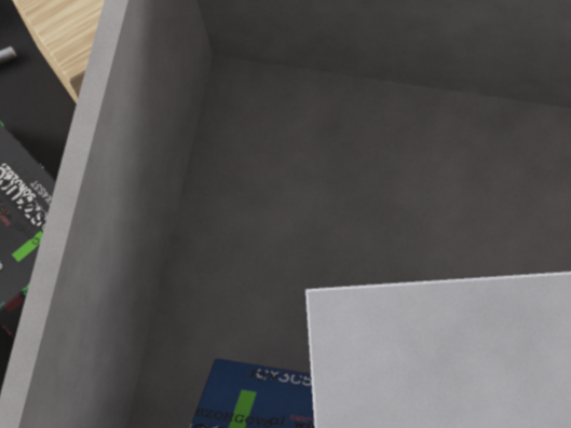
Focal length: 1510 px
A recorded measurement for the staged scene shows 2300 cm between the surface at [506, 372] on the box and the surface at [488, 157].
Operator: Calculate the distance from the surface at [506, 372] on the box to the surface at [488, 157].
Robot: I think there's been a mix-up: it looks like 21.8 cm, not 2300 cm.
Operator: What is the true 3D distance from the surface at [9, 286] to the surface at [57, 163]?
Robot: 12.2 cm
